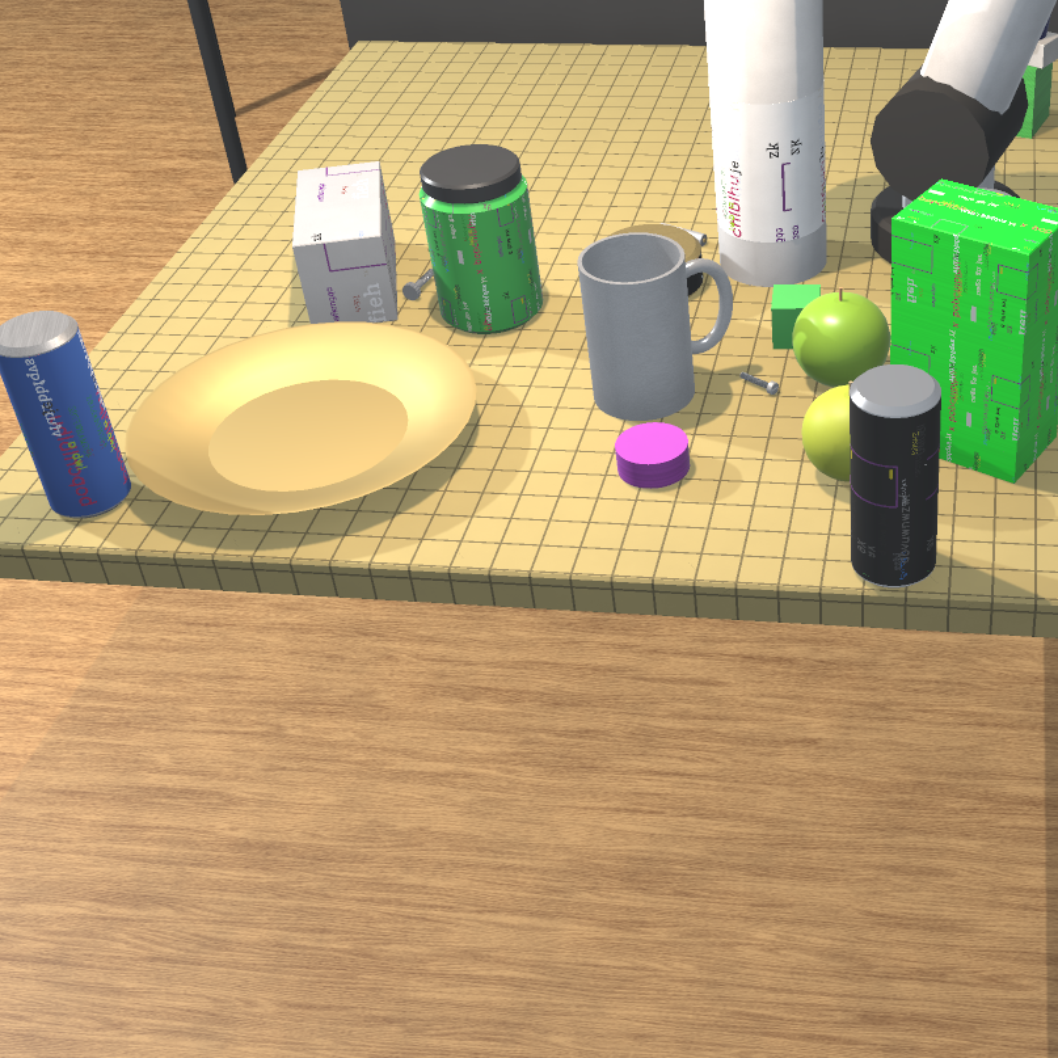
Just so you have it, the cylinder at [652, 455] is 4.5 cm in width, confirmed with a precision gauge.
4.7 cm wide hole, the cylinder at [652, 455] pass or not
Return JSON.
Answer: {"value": true}
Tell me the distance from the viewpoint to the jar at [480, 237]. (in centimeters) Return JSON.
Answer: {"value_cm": 112.4}
